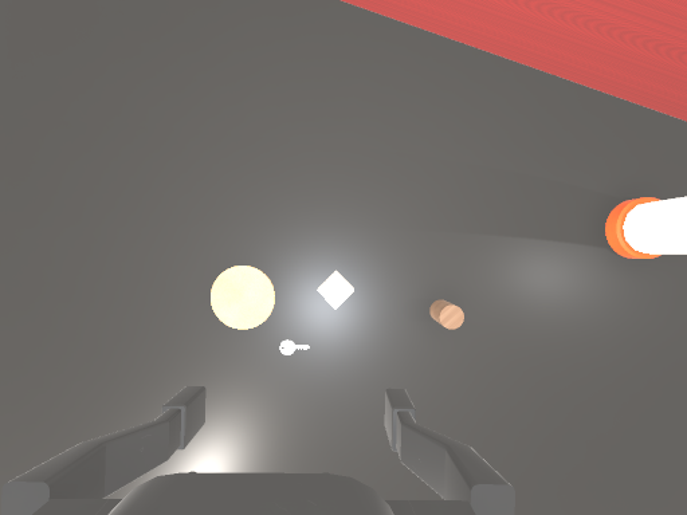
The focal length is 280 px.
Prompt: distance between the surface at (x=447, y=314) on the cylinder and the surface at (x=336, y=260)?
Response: Just about 17.5 centimeters.

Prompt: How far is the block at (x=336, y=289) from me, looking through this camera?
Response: It's 38.6 centimeters away.

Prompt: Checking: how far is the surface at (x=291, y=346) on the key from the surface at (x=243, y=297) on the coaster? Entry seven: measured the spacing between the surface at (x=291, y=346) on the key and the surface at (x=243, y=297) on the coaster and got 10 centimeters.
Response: The stated value is 10 centimeters.

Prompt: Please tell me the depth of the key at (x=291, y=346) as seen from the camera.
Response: 40.4 centimeters from the camera.

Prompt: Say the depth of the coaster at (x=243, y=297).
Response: The camera is 40.2 centimeters from the coaster at (x=243, y=297).

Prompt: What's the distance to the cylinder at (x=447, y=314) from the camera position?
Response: The depth is 36.6 centimeters.

